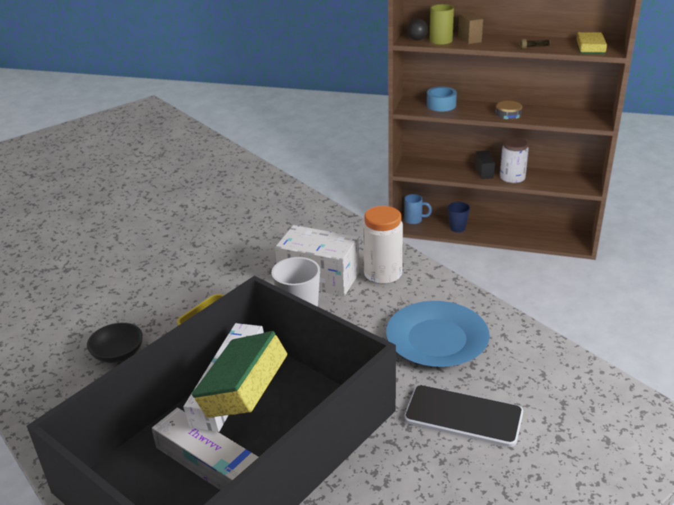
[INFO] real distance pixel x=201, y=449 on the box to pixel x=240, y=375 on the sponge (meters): 0.122
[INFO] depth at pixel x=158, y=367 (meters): 1.042
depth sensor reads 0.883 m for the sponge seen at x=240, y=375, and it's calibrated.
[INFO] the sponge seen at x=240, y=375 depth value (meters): 0.883
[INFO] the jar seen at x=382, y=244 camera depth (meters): 1.206
